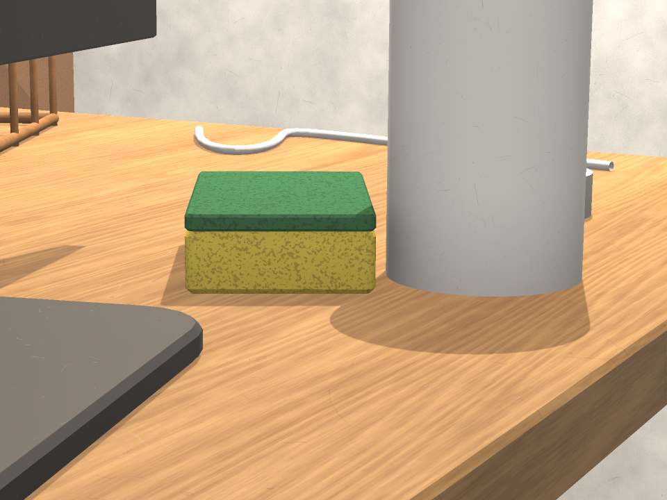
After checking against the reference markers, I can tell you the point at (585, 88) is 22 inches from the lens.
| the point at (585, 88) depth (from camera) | 22 inches. |
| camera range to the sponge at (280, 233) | 22 inches. |
